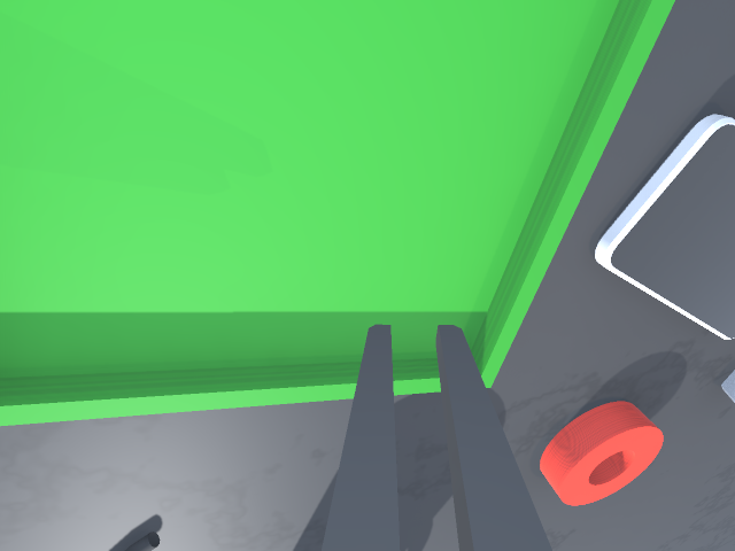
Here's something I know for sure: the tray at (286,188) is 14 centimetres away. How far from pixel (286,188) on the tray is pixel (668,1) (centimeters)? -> 12.9 centimetres
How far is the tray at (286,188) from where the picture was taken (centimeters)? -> 14 centimetres
